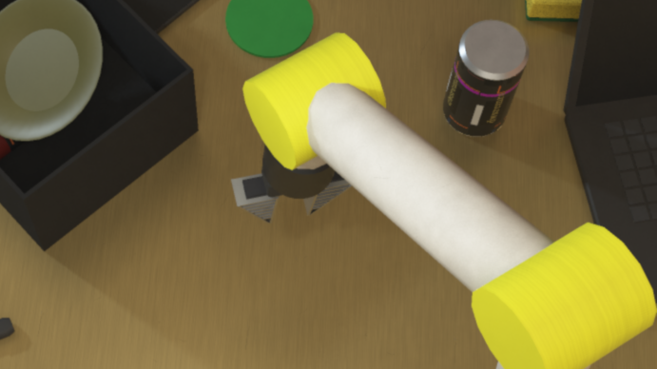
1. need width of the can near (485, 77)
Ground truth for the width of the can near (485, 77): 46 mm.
46 mm wide.
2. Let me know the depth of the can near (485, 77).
The depth is 859 mm.
